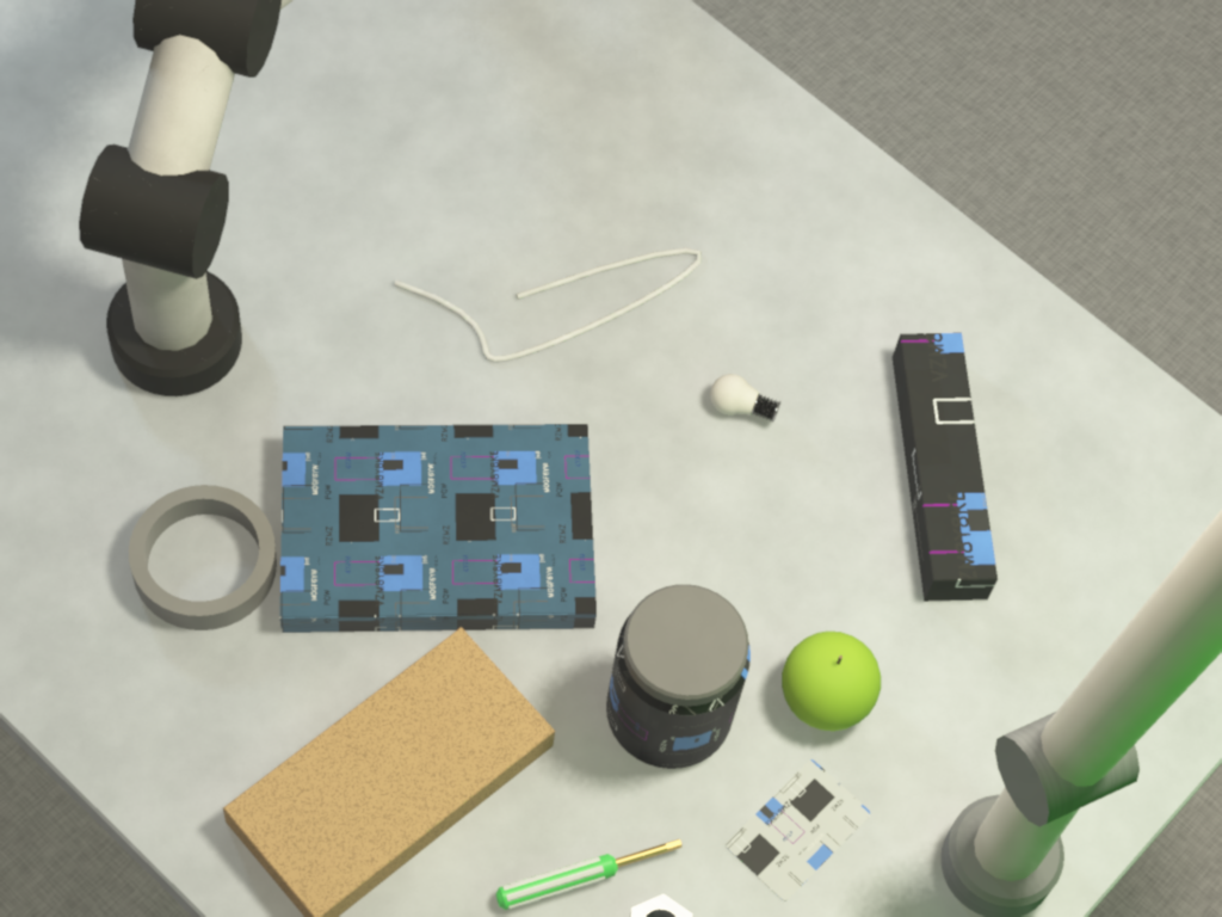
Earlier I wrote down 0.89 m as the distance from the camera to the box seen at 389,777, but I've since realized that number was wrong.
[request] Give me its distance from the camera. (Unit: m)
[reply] 1.57 m or so.
